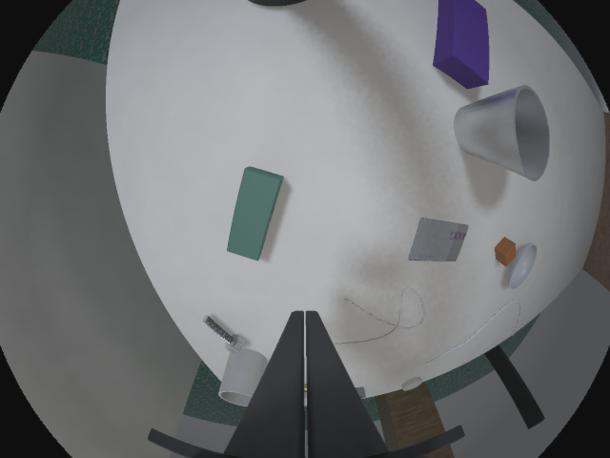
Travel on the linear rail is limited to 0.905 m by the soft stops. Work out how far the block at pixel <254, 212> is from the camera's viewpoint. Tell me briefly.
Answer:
The block at pixel <254, 212> sits 0.172 m from the camera.
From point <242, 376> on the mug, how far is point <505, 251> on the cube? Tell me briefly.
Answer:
The distance from point <242, 376> on the mug to point <505, 251> on the cube is 0.429 m.
